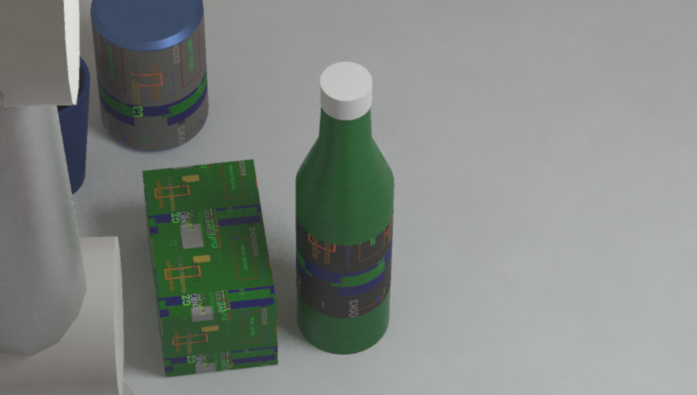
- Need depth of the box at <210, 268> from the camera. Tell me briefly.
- Maybe 62.8 inches.
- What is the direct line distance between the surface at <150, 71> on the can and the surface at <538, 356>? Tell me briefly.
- Close to 12.3 inches.
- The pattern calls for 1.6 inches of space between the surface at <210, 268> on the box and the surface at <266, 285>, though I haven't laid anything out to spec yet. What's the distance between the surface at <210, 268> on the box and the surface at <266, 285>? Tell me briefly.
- Around 1.5 inches.
